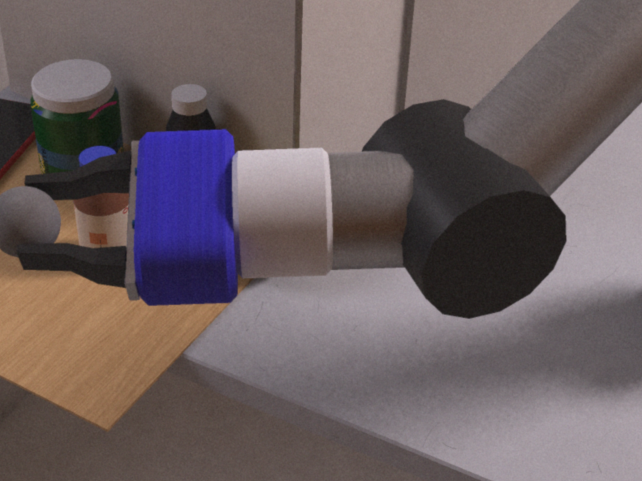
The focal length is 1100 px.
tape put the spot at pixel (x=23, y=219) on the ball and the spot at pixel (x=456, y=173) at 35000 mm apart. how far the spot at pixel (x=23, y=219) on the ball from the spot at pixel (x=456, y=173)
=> 35000 mm can't be right. It looks like about 230 mm.
